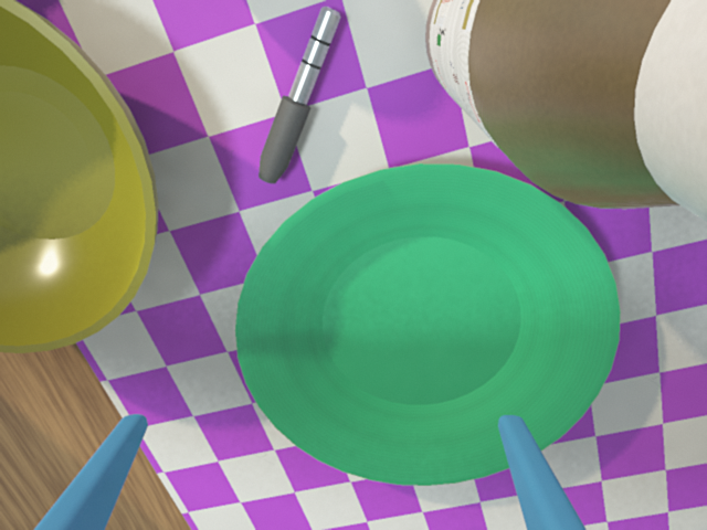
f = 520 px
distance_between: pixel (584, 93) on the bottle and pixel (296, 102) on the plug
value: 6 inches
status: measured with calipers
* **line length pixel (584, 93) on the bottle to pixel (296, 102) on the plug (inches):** 6
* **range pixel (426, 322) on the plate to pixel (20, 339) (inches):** 7
